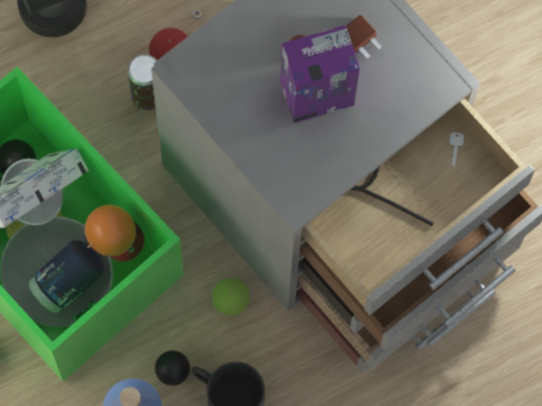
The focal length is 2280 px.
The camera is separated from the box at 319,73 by 10.2 feet.
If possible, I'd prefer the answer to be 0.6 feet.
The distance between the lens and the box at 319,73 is 10.2 feet.
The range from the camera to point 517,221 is 11 feet.
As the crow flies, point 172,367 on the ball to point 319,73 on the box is 2.2 feet.
